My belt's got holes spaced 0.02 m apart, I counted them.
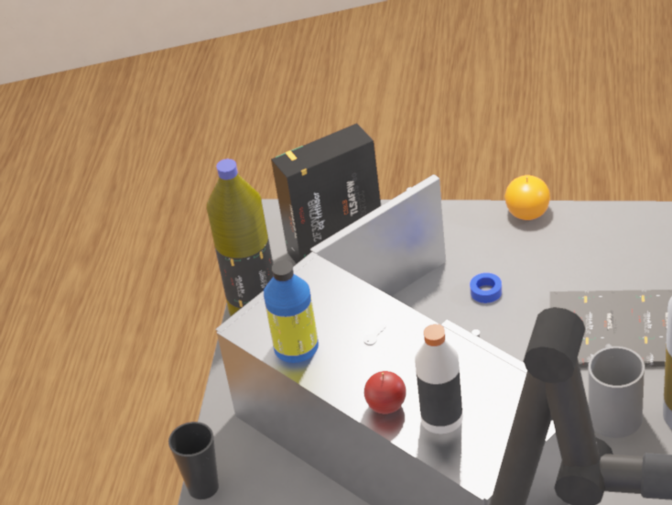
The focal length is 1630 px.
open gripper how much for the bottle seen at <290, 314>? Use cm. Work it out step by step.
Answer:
Distance from the camera ≈ 232.3 cm
Opposite edges: (267, 315), (312, 307)
Size in the image = √((312 - 267)² + (315 - 307)²) = 46 px
True size = distance from the camera × size in the image / focal length = 232.3 × 46 / 1630 = 6.6 cm
